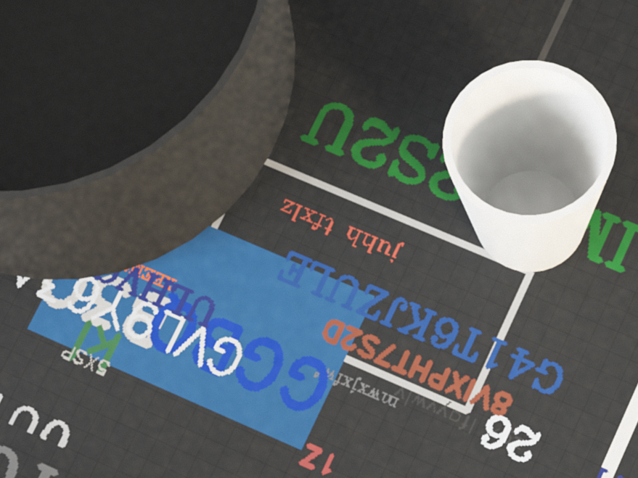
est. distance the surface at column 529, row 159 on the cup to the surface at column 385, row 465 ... 5.5in
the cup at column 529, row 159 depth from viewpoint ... 38.5in
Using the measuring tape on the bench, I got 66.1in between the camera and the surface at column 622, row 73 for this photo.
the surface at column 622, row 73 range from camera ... 66.1in
